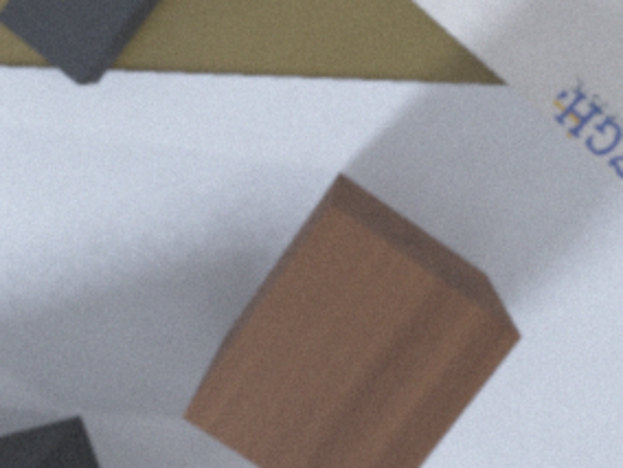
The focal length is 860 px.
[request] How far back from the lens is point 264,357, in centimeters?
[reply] 22.4 cm
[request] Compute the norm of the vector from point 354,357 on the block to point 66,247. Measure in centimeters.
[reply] 12 cm
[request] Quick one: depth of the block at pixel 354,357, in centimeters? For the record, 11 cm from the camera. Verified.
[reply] 11 cm
